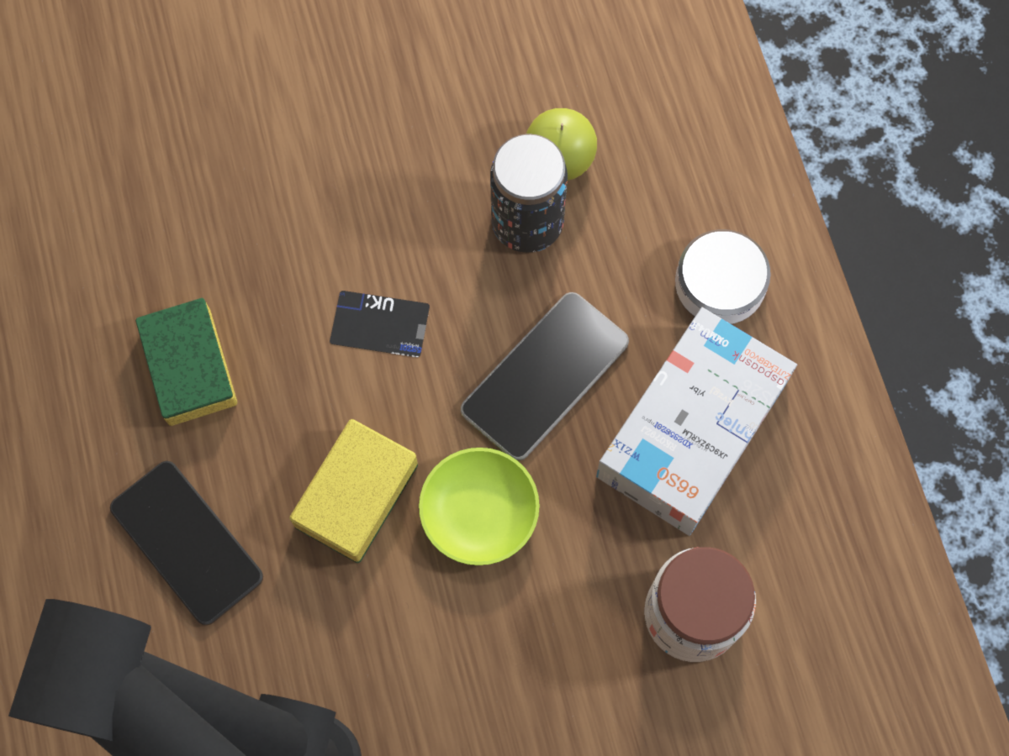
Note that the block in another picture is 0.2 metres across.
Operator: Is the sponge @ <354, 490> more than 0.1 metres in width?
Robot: nope
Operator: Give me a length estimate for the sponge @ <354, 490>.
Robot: Probably 0.11 metres.
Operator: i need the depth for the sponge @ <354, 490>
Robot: Looks like 1.34 metres.
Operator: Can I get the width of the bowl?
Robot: Looks like 0.11 metres.
